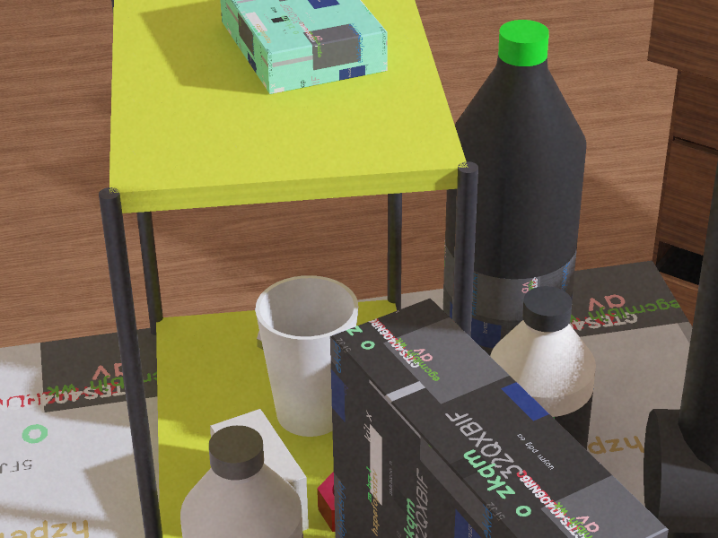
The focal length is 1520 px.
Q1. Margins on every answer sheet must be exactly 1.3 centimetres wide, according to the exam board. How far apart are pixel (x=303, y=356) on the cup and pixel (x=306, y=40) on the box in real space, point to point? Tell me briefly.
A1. It comes to 24.8 centimetres.

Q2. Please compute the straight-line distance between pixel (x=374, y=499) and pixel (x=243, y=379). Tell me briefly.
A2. Somewhere around 38.9 centimetres.

